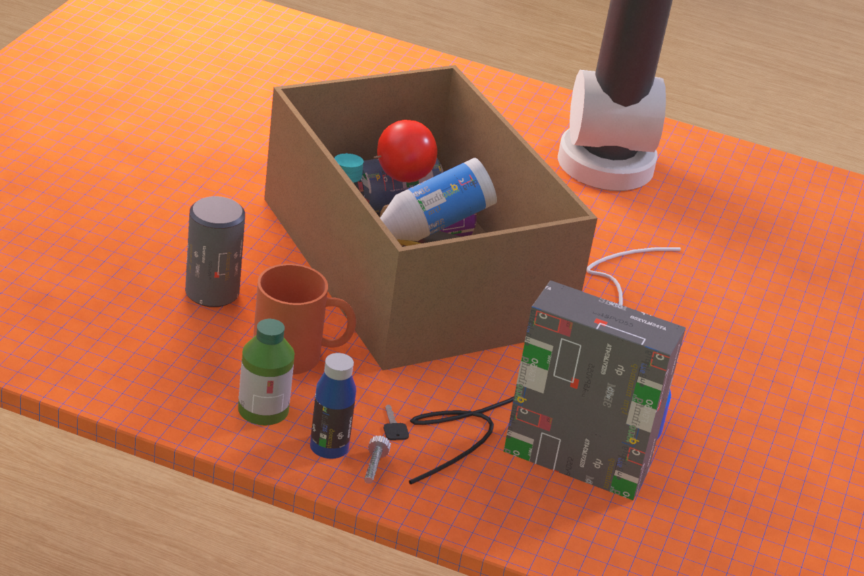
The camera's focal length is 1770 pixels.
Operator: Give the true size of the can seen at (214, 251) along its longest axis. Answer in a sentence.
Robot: Along its longest axis, the can seen at (214, 251) measures 0.13 metres.
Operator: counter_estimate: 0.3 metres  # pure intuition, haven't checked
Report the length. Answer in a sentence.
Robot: The overall length of the can seen at (214, 251) works out to 0.13 metres.
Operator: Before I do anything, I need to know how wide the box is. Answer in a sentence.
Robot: The box has a width of 0.16 metres.
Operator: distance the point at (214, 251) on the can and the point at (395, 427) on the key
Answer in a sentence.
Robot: The vector from the point at (214, 251) on the can to the point at (395, 427) on the key has a length of 0.31 metres.
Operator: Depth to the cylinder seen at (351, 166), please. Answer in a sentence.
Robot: The camera is separated from the cylinder seen at (351, 166) by 2.25 metres.
